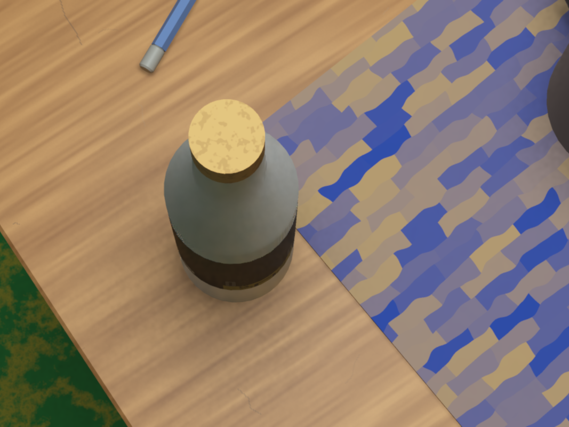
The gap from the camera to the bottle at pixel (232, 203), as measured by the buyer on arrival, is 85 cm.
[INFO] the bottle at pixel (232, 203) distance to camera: 85 cm
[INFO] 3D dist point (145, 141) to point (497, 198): 23 cm
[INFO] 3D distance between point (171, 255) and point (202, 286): 4 cm
